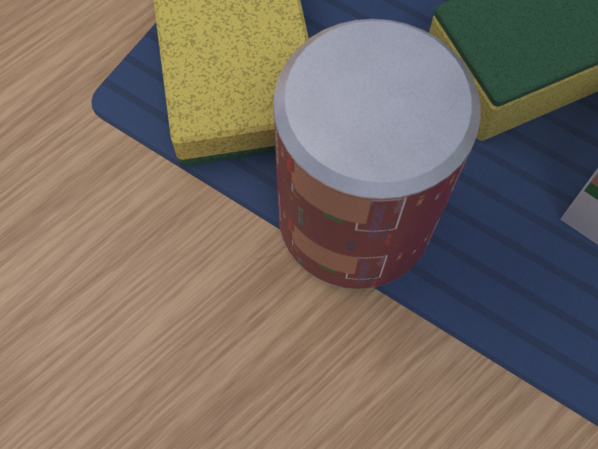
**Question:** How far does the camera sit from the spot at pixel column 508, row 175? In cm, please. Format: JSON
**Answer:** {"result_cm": 37.8}

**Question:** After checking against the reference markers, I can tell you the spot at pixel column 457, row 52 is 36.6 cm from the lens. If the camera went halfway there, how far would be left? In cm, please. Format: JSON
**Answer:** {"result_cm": 18.3}

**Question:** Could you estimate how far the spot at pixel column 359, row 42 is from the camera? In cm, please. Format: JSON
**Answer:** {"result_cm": 27.5}

